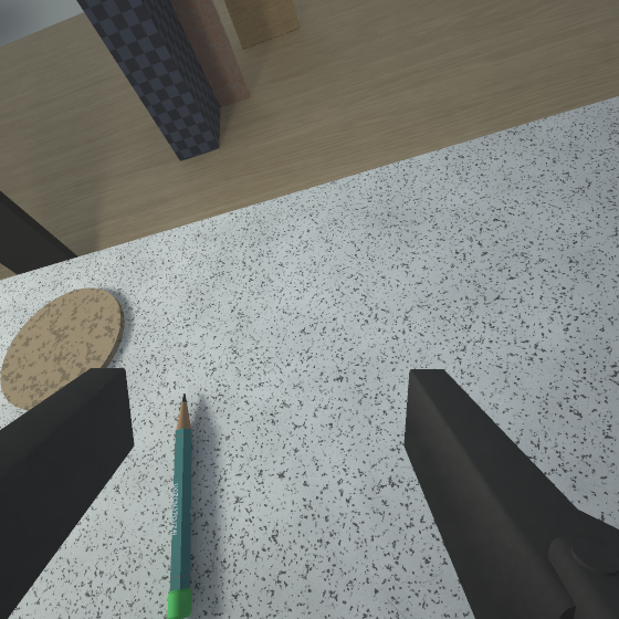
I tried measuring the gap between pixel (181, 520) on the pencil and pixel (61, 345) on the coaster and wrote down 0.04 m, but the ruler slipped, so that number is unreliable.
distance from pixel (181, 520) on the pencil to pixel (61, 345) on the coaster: 0.149 m.
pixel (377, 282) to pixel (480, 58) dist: 1.861 m.
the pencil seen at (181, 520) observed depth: 0.171 m.
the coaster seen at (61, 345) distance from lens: 0.253 m.
